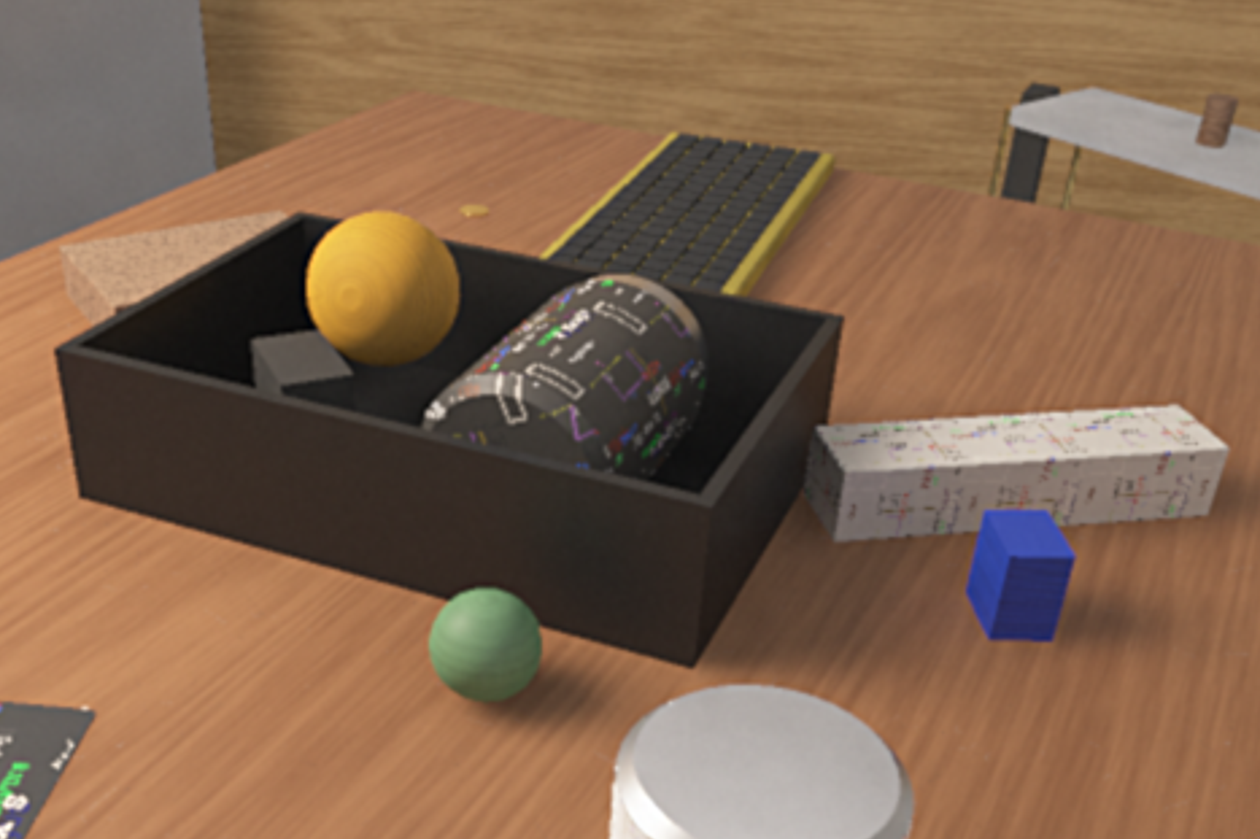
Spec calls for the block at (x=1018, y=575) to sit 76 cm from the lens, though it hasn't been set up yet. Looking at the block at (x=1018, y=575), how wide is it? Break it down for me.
Distance ≈ 59.7 cm
Endpoints: (971, 565), (1066, 587)
Size in pixels = √((1066 − 971)² + (587 − 565)²) = 98 px
Focal length ≈ 1450 px
Actual size = distance × size in pixels / focal length = 59.7 × 98 / 1450 = 4.0 cm
